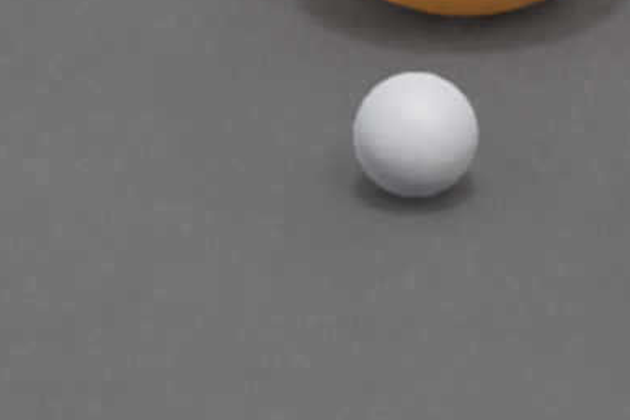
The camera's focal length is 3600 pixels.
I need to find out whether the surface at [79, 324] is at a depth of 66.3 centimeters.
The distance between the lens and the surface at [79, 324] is 73.1 centimeters.
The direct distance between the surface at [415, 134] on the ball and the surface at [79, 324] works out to 8.5 centimeters.
